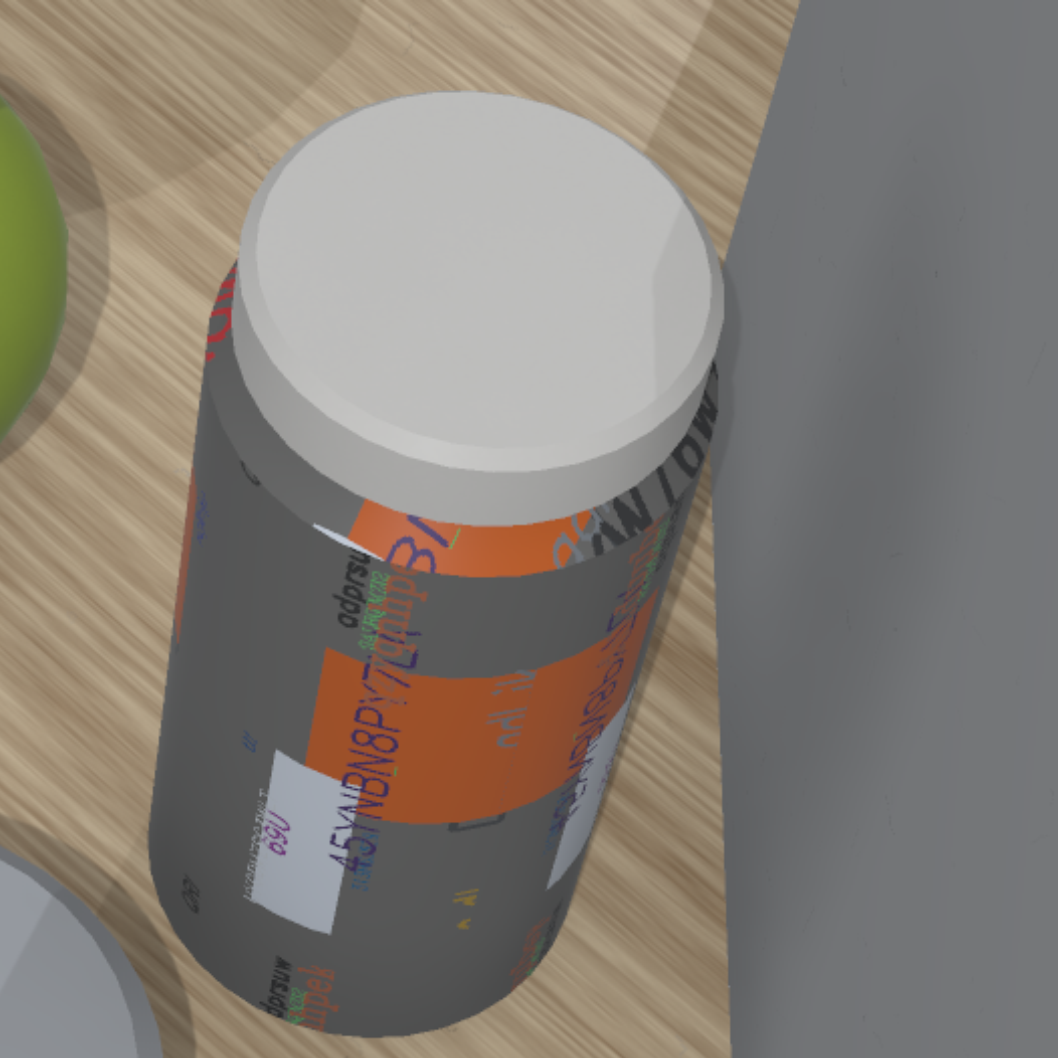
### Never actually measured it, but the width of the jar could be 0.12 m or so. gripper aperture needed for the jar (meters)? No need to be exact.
around 0.06 m

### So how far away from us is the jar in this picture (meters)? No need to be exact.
around 0.46 m

